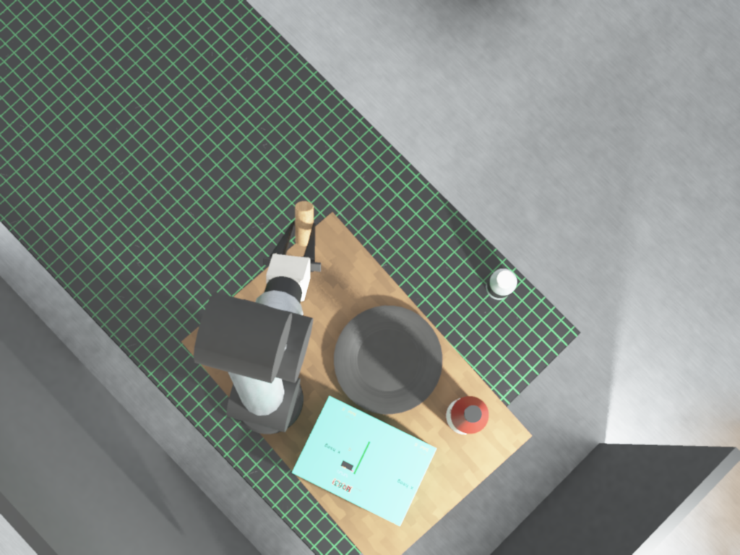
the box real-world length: 0.22 m.
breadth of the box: 0.15 m.
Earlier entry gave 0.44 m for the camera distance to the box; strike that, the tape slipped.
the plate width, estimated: 0.2 m.
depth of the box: 1.95 m.
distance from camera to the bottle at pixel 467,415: 1.84 m.
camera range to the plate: 2.04 m.
